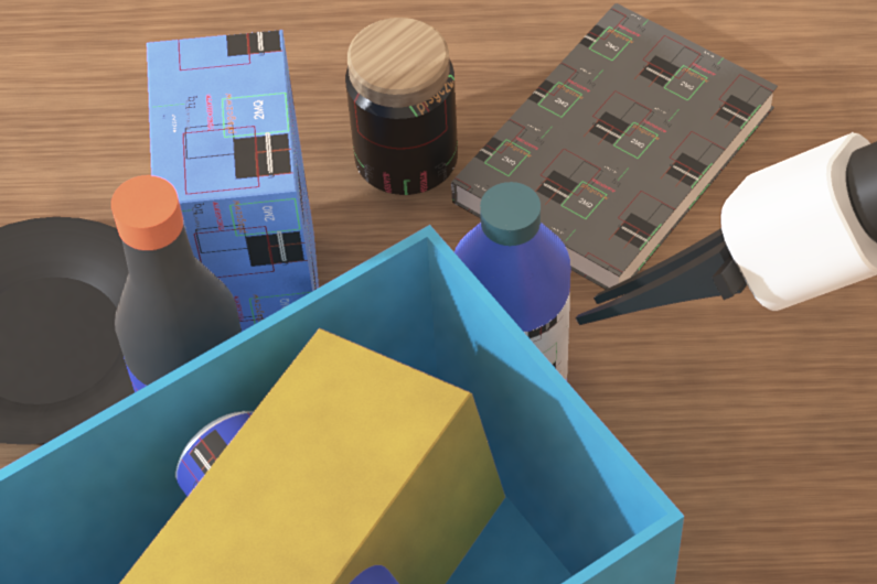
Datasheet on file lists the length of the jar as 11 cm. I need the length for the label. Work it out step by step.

Real size = 11.0 cm (as stated)
There's nothing to calculate: the length is 11.0 cm.
